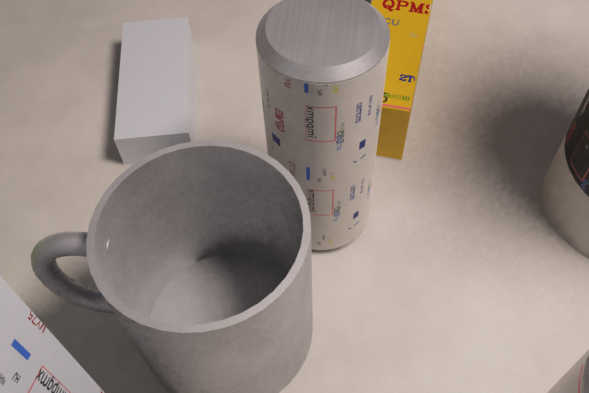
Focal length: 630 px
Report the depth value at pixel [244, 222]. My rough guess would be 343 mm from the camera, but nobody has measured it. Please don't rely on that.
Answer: around 312 mm
